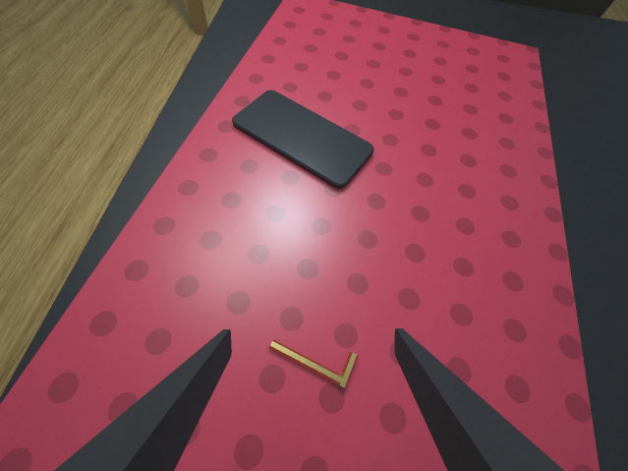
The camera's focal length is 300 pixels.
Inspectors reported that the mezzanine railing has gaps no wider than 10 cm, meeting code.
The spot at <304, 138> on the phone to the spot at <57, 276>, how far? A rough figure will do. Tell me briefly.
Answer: Roughly 106 cm in a straight line.
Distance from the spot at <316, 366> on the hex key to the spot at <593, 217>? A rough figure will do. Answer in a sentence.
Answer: They're about 32 cm apart.
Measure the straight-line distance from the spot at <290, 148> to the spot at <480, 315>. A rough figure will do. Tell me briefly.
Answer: Around 23 cm, point to point.
